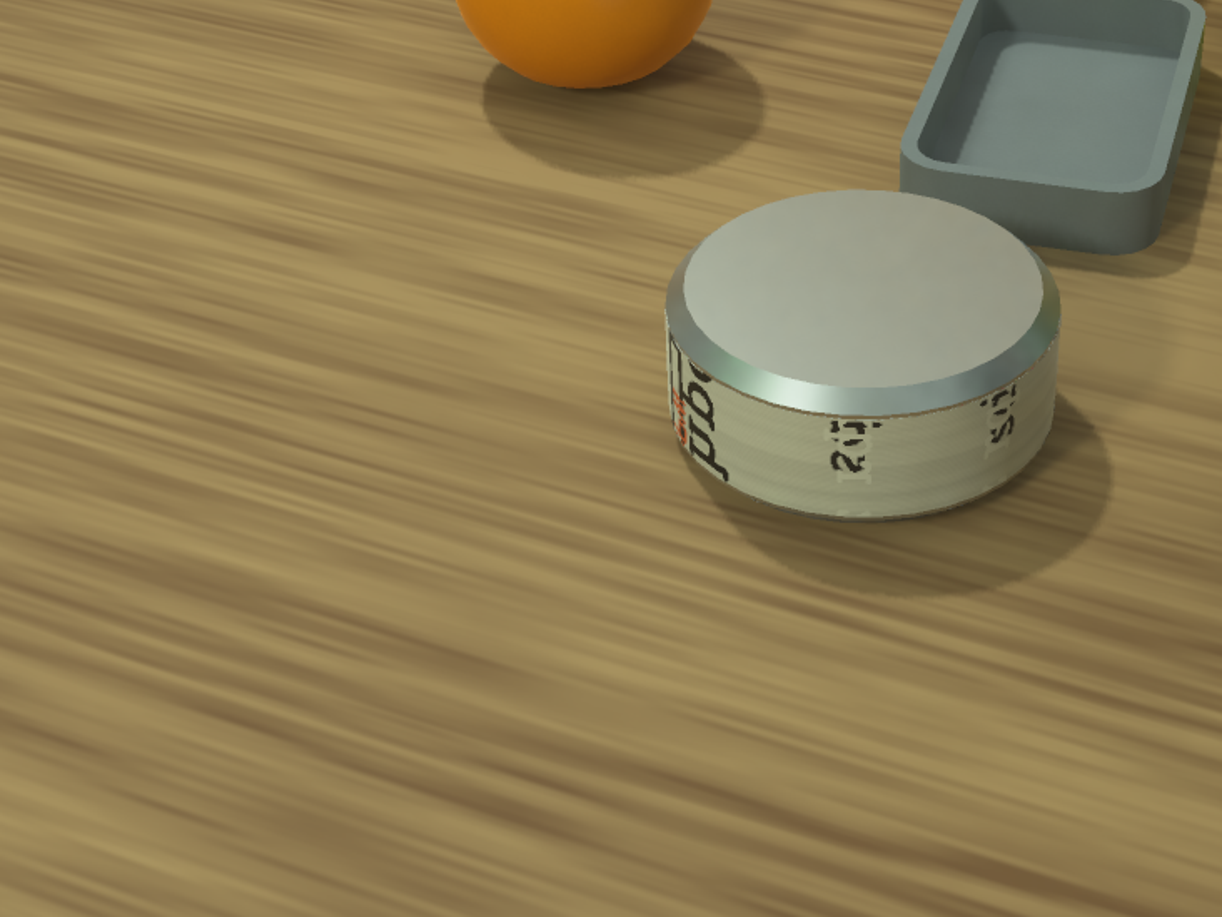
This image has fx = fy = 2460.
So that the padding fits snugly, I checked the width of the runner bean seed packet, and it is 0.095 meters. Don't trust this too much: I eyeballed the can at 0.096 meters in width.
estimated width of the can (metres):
0.082
